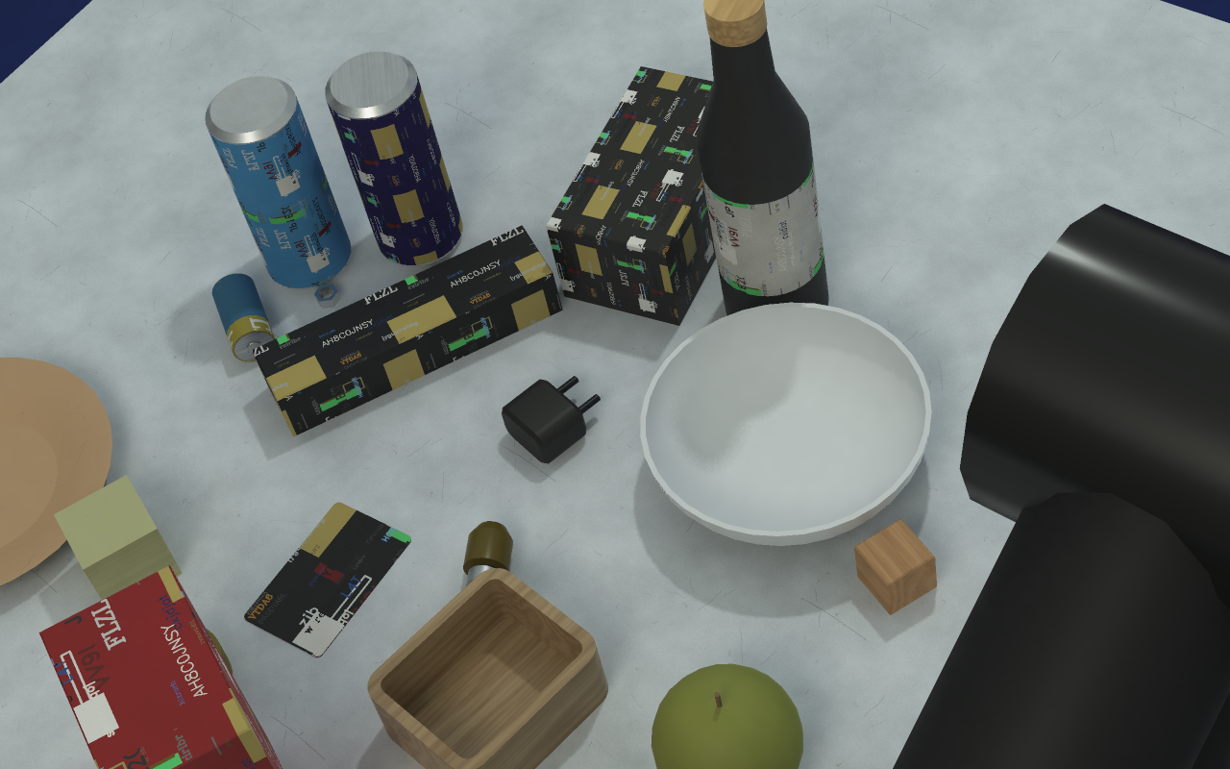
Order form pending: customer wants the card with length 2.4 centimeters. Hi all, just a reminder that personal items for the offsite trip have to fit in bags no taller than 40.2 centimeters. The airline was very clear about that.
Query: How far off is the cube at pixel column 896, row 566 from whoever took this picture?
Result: About 109.2 centimeters.
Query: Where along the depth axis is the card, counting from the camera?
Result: About 117.5 centimeters.
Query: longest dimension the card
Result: About 8.5 centimeters.
